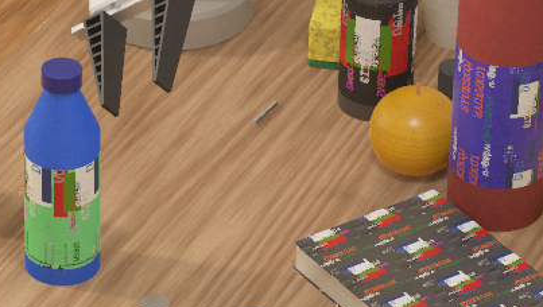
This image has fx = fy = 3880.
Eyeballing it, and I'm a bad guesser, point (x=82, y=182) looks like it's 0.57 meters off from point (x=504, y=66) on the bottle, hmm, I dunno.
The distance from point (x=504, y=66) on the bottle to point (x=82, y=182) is 0.33 meters.
